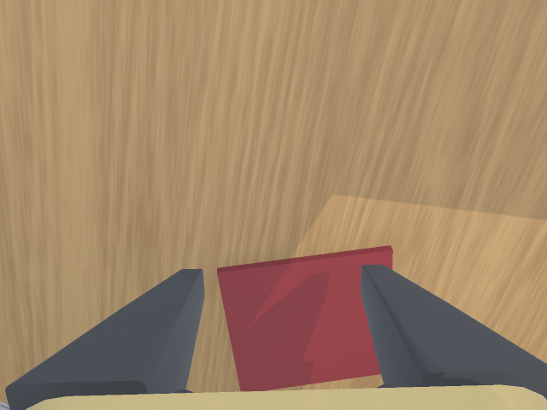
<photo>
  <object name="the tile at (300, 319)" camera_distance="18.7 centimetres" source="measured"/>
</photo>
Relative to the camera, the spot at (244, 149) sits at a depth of 15.5 centimetres.
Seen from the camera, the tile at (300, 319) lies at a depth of 18.7 centimetres.
